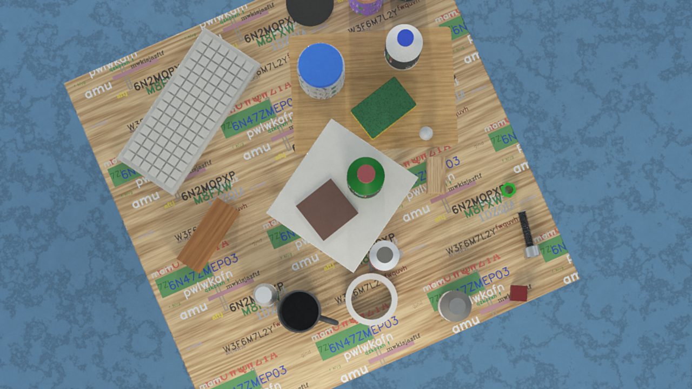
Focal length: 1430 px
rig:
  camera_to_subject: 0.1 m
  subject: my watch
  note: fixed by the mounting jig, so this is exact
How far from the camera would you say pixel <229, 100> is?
2.72 m
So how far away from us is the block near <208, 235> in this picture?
2.67 m
